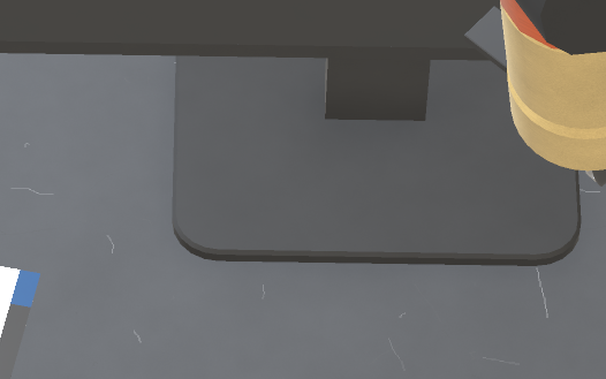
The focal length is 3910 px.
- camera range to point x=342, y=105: 2.13 meters
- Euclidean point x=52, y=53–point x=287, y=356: 0.2 meters
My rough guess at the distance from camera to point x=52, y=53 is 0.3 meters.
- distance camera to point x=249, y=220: 2.1 meters
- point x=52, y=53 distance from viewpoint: 2.08 meters
